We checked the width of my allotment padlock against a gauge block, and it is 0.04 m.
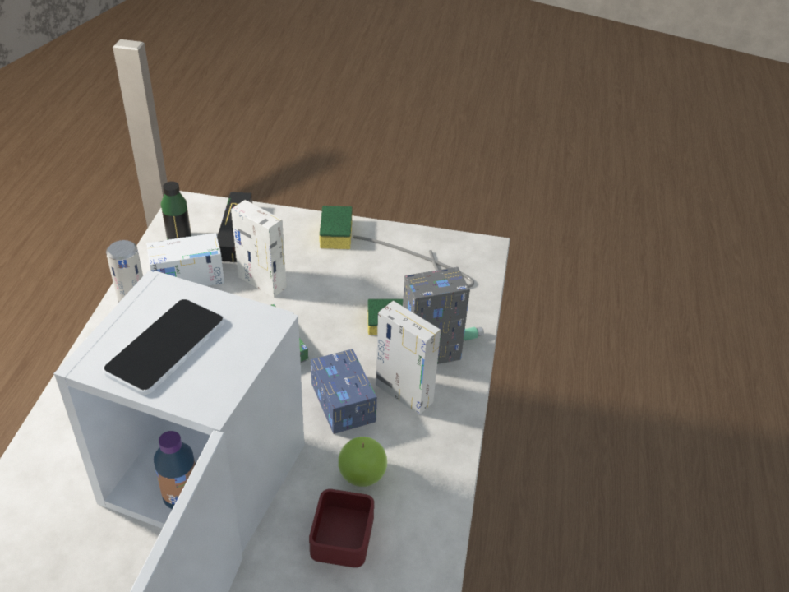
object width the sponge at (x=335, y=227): 0.06 m
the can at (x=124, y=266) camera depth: 1.52 m
